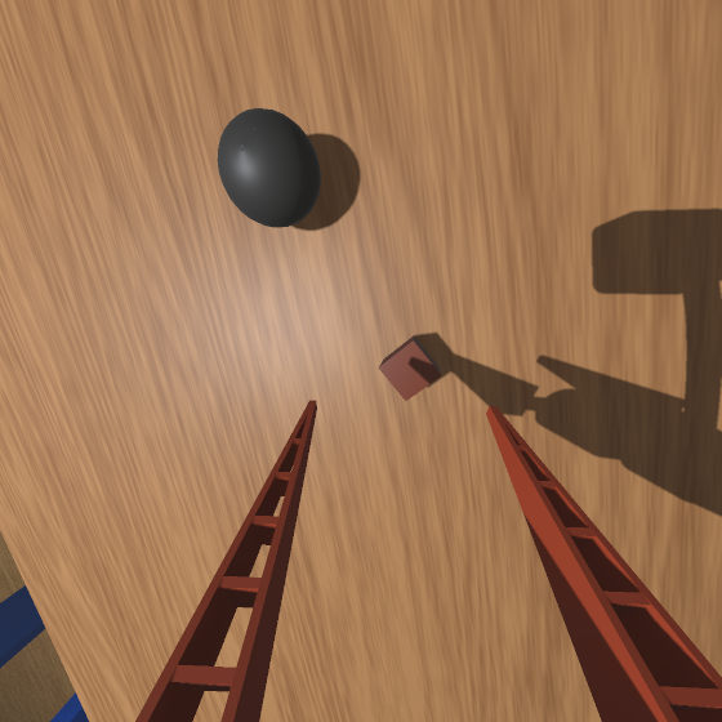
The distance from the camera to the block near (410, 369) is 19cm.
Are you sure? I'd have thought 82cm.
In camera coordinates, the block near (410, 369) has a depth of 19cm.
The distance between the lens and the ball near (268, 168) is 15cm.
